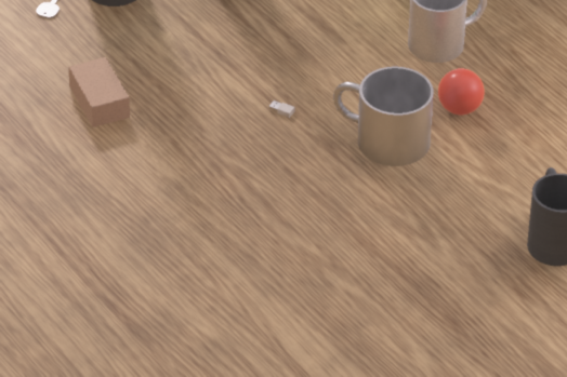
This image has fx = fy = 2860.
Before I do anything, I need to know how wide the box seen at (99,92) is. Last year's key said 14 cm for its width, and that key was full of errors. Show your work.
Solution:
Distance from the camera: about 349.2 cm
Endpoints: (79, 103), (118, 81)
Size in the image = sqrt((118 - 79)^2 + (103 - 81)^2) = 45 px
Real size = distance from the camera * size in the image / focal length = 349.2 * 45 / 2860 = 5.5 cm
